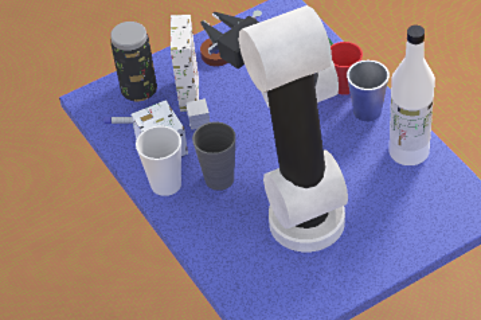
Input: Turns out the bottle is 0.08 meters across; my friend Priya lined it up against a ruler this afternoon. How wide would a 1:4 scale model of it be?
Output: That comes to 0.02 meters.
